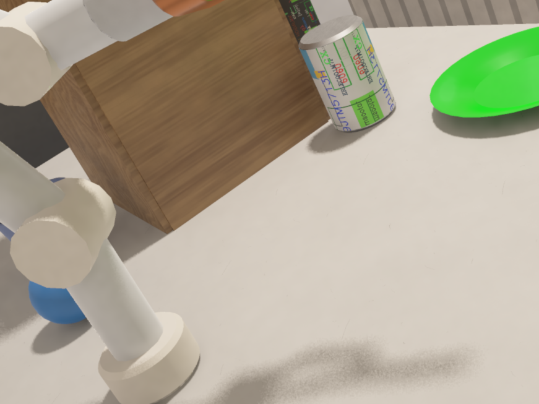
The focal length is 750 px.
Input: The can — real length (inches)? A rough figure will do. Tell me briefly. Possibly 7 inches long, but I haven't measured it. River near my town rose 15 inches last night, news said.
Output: Probably 5 inches.
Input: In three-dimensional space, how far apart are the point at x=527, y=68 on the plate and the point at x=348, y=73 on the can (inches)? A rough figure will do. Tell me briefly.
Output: Approximately 7 inches.
